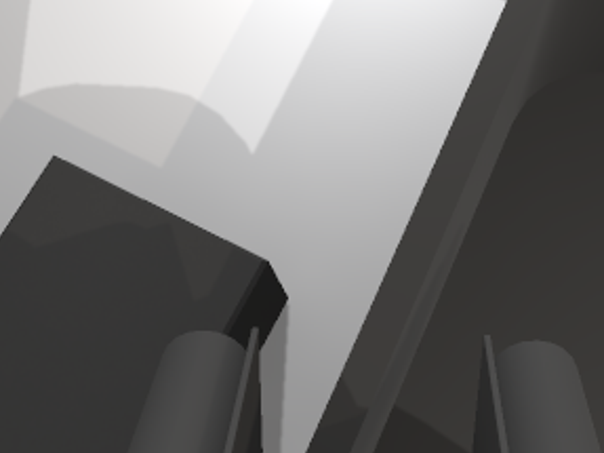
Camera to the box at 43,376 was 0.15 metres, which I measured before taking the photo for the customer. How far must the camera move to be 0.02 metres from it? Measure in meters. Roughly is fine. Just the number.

0.13

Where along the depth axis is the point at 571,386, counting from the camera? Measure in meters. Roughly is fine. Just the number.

0.11

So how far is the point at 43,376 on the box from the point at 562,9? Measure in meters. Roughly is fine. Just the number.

0.1

